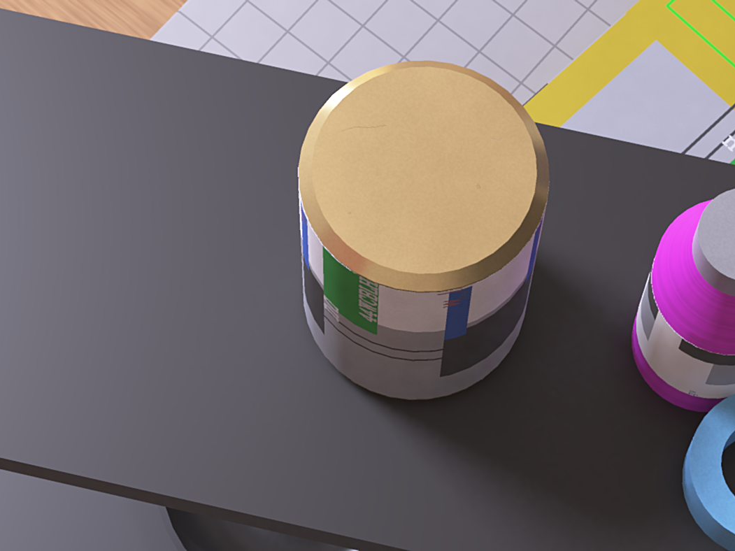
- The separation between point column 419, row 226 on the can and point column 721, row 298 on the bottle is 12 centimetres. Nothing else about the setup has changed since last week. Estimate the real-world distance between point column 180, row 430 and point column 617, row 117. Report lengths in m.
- 0.864 meters.
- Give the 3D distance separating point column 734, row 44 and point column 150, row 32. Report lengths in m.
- 1.002 meters.
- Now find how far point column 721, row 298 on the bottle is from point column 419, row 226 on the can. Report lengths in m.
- 0.12 meters.
